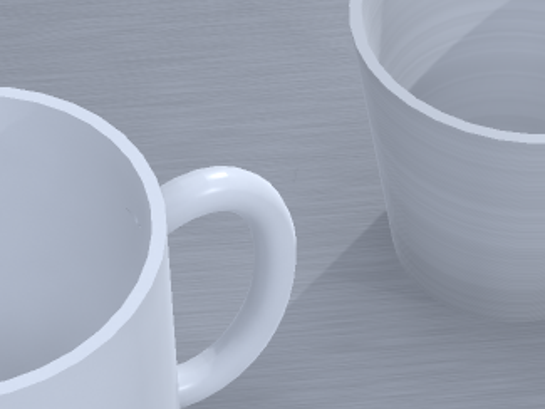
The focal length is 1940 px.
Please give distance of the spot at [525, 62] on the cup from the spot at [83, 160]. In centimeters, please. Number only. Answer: 15.8
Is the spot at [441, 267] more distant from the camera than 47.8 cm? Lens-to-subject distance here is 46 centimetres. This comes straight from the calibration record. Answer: no
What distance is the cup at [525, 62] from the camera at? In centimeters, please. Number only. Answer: 48.7
